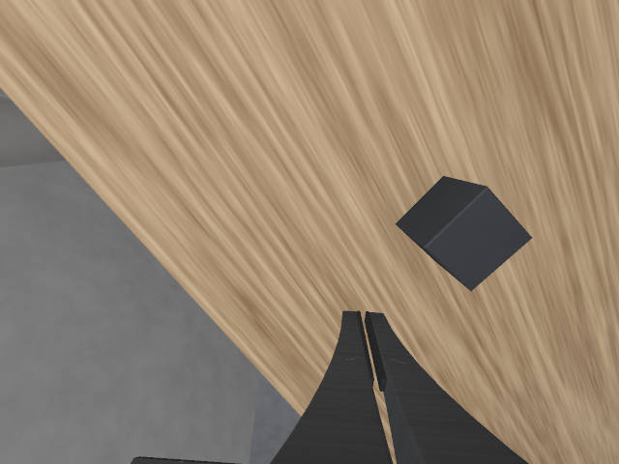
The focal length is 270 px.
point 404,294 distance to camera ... 0.195 m
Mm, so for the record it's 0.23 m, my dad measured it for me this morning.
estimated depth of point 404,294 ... 0.23 m
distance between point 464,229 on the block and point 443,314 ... 0.112 m
